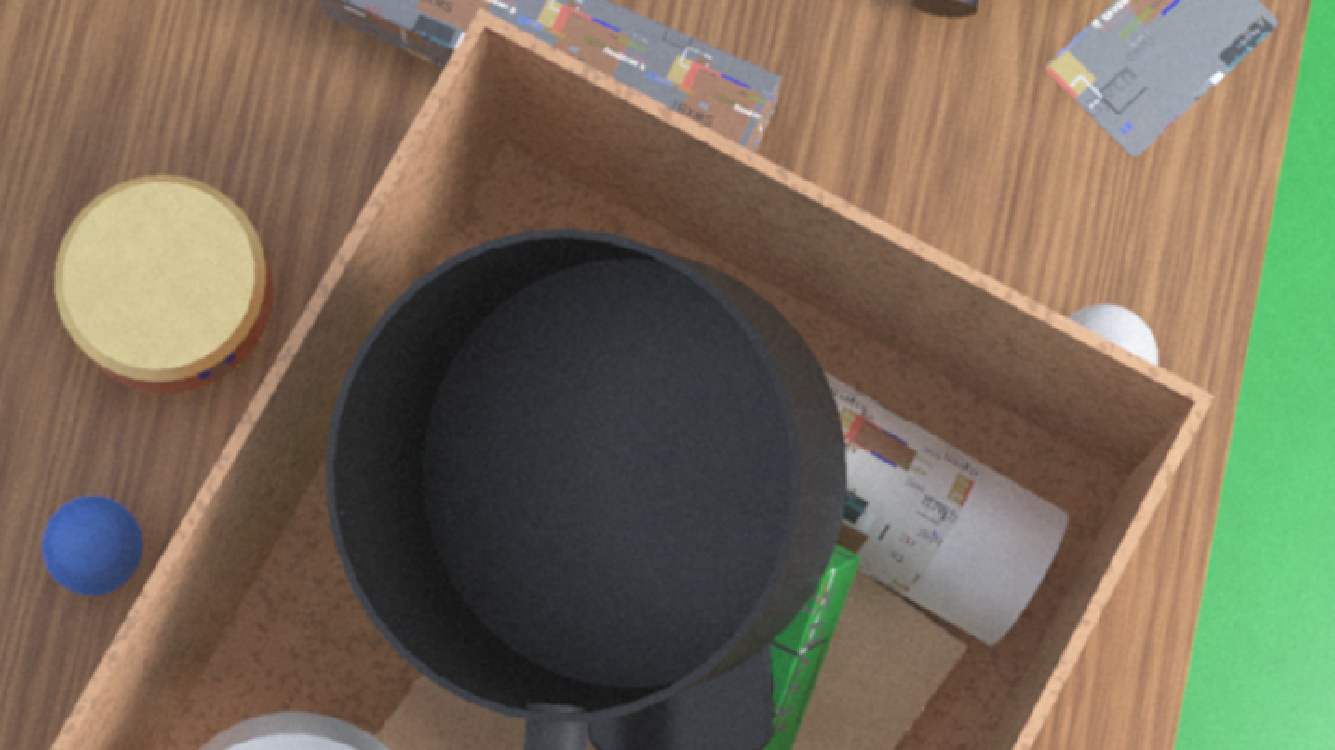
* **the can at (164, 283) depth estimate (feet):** 4.3
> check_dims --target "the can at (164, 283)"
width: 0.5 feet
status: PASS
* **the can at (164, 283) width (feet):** 0.5
